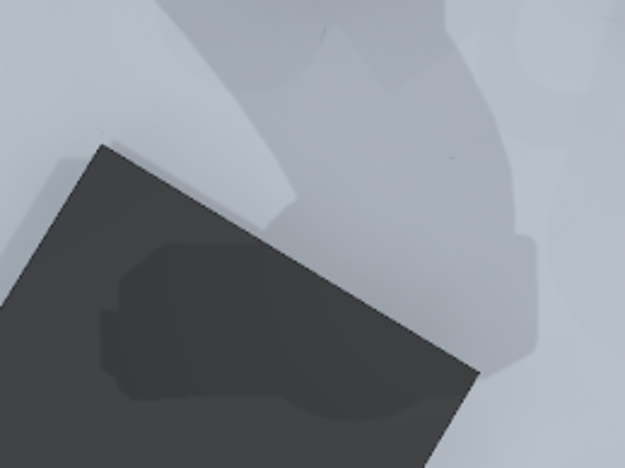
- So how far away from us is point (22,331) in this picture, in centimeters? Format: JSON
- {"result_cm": 36.8}
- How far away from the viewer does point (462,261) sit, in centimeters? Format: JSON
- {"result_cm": 42.6}
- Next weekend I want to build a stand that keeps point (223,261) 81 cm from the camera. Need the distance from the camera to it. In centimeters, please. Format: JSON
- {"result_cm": 38.4}
